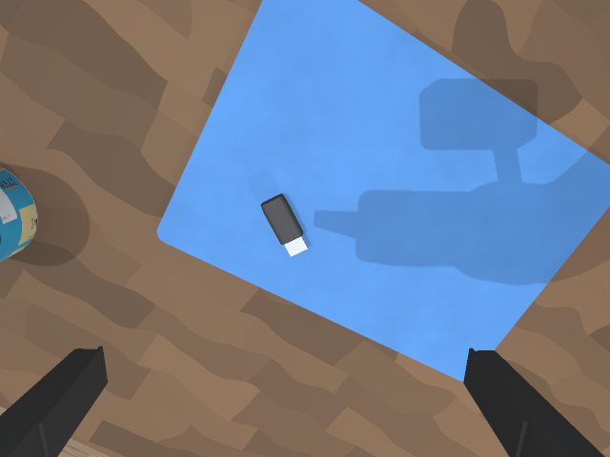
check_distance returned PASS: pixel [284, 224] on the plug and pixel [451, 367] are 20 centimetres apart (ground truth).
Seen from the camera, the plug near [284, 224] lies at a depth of 28.4 centimetres.
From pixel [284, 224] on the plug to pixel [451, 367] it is 20 centimetres.
